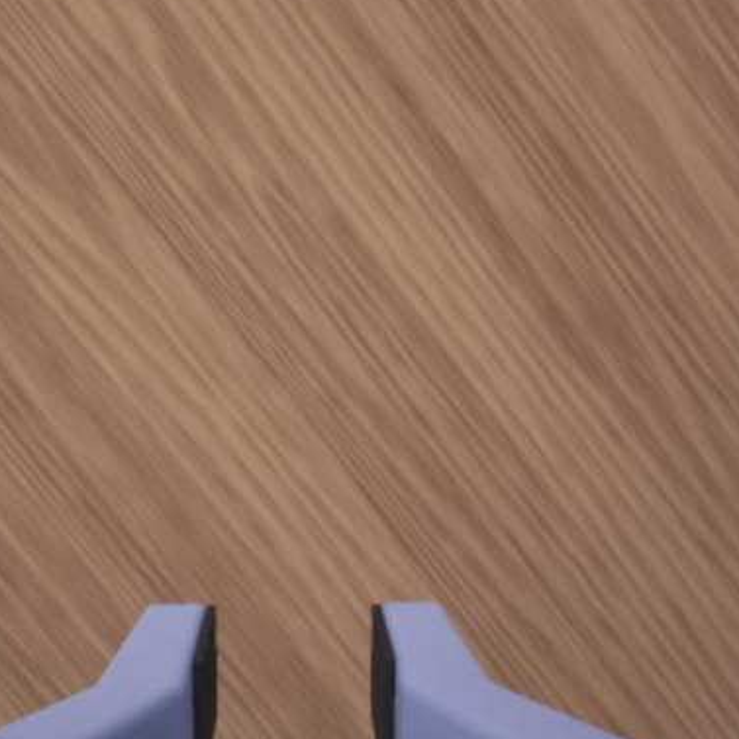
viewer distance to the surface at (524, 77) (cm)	19.6
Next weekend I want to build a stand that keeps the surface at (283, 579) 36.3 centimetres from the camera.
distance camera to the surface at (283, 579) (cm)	20.5
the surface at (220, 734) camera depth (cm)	20.9
